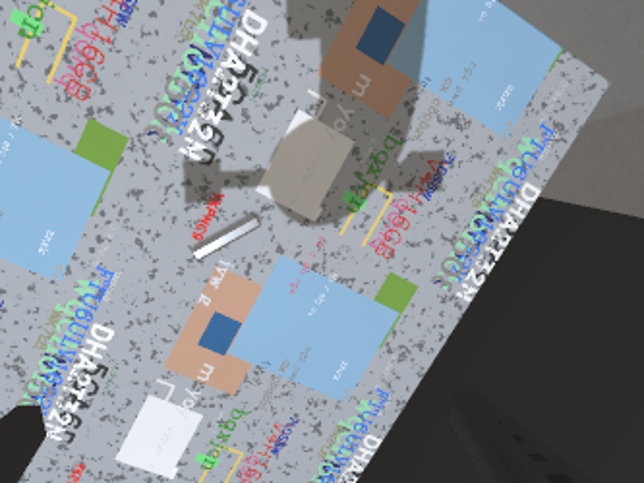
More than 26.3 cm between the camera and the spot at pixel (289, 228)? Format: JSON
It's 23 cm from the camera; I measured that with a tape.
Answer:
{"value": false}
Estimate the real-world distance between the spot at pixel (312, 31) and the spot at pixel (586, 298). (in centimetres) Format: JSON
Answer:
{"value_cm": 43.7}
